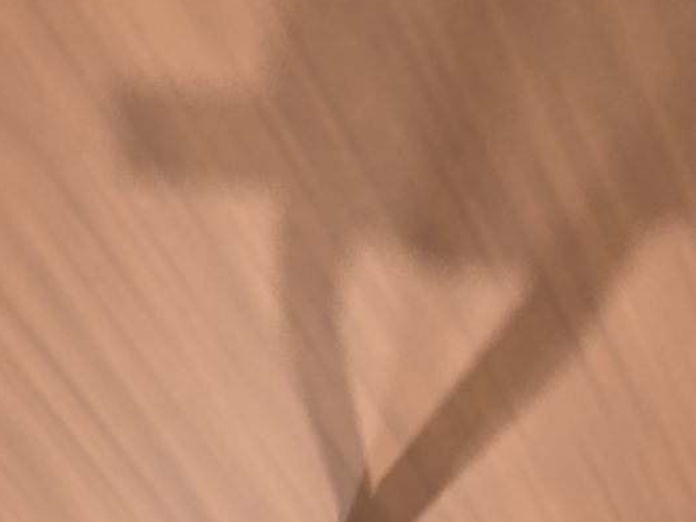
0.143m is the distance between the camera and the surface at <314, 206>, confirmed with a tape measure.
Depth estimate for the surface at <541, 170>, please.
0.135m from the camera.
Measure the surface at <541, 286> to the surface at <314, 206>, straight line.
0.049m
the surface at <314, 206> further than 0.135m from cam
Yes.
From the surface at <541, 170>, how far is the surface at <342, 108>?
I get 0.04m.
